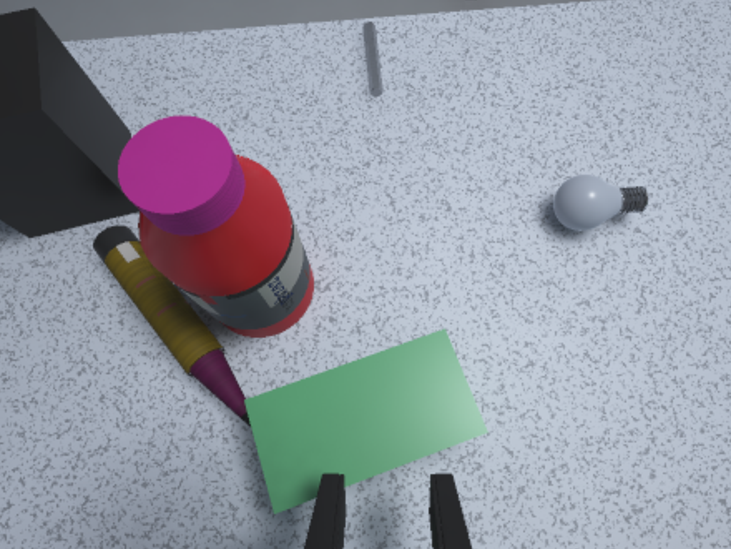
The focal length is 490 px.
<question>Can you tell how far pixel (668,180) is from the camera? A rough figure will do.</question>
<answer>About 24 centimetres.</answer>
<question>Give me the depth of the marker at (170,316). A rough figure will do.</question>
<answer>About 20 centimetres.</answer>
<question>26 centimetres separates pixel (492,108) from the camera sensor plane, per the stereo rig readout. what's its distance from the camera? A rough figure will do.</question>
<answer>26 centimetres.</answer>
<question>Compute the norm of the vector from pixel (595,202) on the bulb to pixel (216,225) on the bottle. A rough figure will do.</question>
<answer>About 16 centimetres.</answer>
